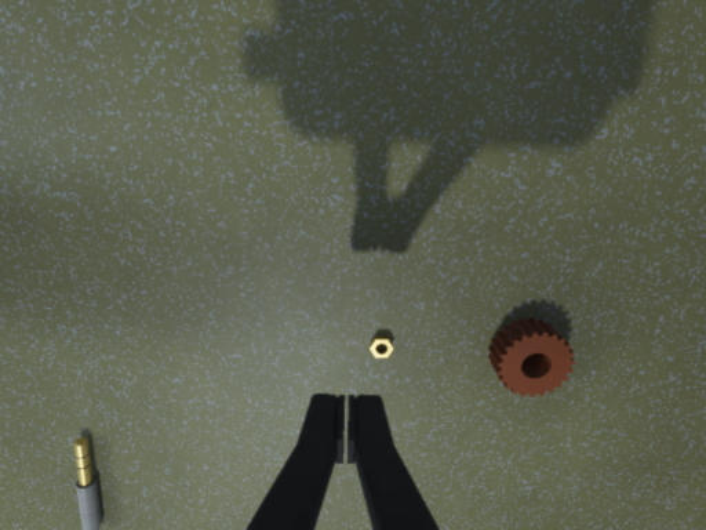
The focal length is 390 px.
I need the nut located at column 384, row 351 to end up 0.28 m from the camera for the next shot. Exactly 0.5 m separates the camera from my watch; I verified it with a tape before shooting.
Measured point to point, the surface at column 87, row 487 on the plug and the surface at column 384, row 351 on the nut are 0.187 m apart.
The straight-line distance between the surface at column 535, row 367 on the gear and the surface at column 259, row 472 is 0.163 m.
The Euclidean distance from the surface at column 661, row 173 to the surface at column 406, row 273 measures 0.115 m.
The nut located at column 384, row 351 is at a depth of 0.192 m.
